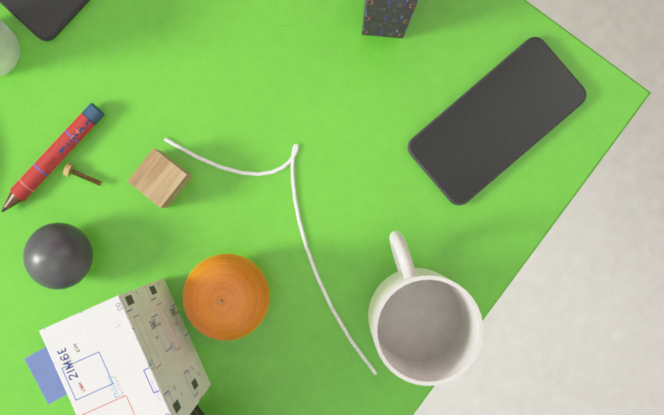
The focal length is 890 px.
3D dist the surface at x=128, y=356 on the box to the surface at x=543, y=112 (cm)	40.5
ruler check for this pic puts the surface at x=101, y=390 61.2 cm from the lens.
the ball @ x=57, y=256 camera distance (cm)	72.2
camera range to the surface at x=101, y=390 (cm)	61.2
